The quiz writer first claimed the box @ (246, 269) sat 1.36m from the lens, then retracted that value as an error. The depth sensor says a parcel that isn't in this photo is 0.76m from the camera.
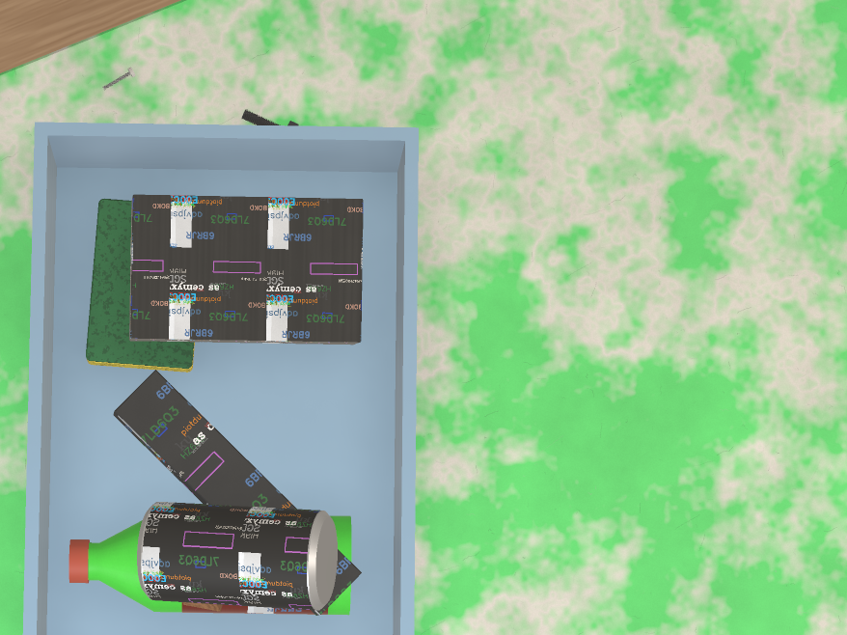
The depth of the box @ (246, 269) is 2.36m.
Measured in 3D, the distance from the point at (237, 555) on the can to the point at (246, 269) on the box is 0.21m.
